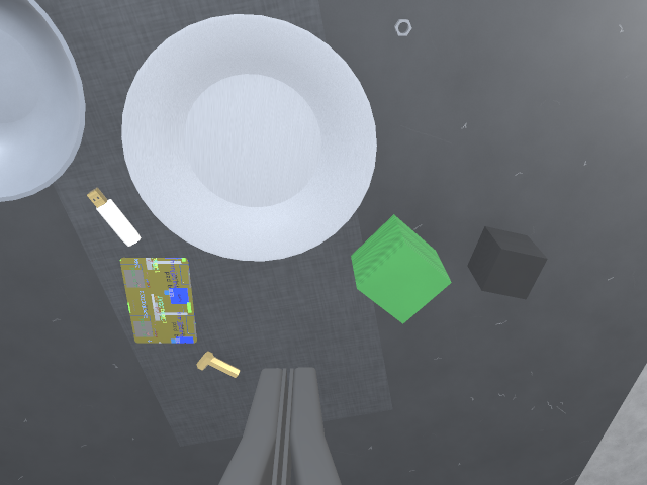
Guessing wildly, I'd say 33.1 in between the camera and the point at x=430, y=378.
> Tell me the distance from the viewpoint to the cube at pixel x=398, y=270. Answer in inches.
14.1 in
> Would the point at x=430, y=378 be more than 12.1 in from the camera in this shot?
Yes
